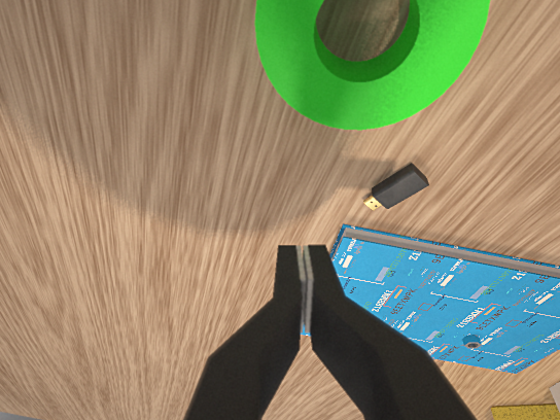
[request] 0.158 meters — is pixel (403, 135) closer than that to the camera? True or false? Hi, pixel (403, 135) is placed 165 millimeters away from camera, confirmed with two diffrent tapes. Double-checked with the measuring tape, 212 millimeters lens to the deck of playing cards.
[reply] false
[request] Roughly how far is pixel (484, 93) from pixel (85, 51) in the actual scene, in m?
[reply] 0.18
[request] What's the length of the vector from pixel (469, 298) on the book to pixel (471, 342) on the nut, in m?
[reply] 0.055
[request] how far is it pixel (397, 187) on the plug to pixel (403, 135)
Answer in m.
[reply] 0.028
